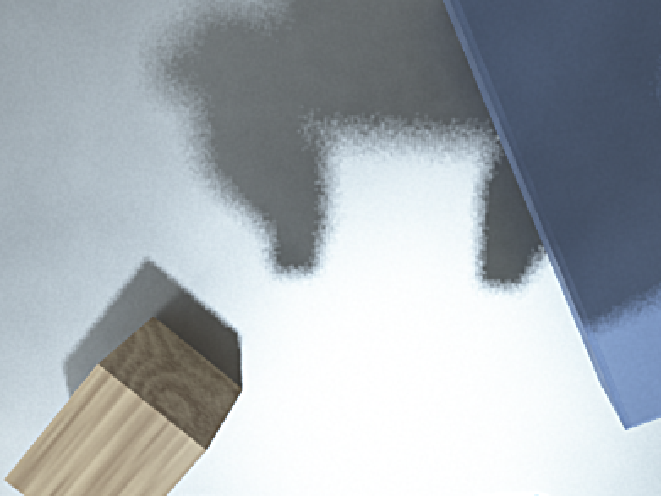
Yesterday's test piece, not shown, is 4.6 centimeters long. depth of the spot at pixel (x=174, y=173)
17.3 centimeters.

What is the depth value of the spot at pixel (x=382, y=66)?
16.1 centimeters.

